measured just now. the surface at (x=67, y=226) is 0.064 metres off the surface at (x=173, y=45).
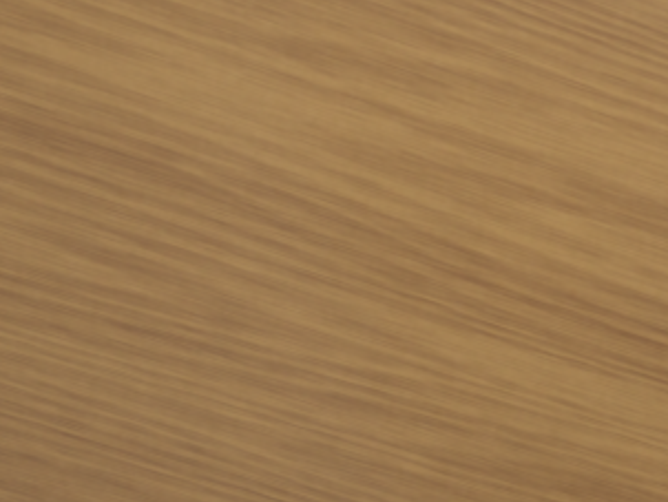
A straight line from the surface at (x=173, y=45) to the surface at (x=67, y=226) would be 0.064 metres long.
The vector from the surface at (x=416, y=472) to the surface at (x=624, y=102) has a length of 0.131 metres.
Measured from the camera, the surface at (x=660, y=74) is 0.3 metres away.
